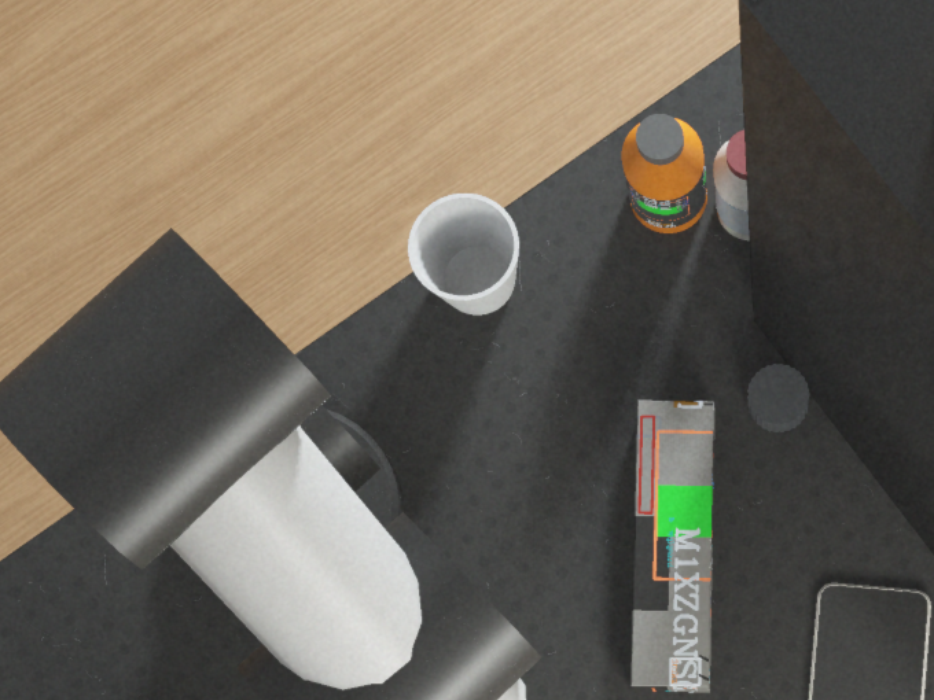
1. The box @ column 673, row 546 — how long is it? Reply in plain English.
Around 0.19 meters, longest side.
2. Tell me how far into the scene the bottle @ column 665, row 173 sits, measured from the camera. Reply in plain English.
Close to 1.75 meters.
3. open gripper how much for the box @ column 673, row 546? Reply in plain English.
Around 0.05 meters across.
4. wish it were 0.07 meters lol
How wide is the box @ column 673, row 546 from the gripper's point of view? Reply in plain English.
I'd estimate 0.05 meters.
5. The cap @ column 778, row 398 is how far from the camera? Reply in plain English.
The depth is 1.81 meters.
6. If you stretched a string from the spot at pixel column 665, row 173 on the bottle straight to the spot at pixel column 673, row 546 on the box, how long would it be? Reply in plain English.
Close to 0.24 meters.
